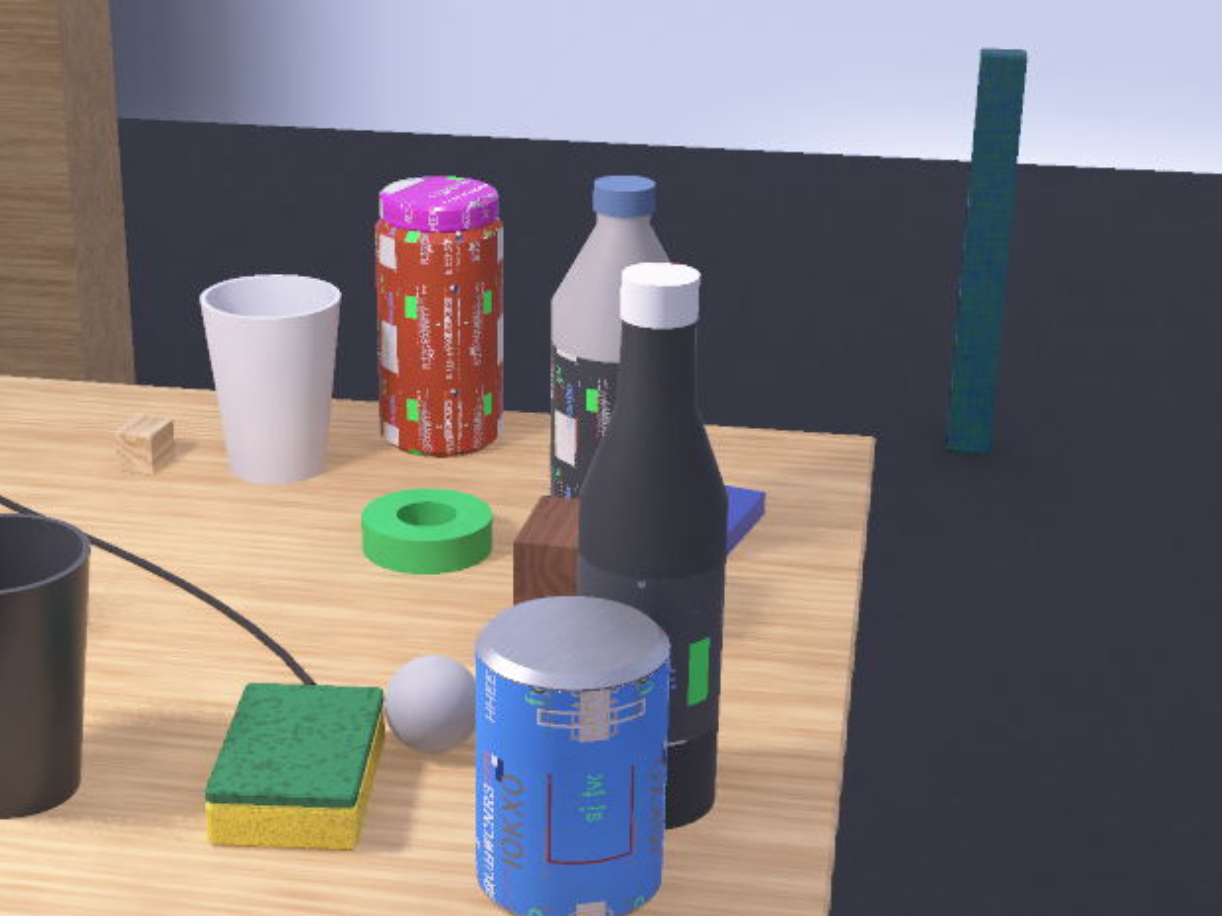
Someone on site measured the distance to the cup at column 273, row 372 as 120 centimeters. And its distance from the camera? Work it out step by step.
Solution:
Depth = 120.0 cm (your figure)
There's nothing to calculate: the depth is 120.0 cm.
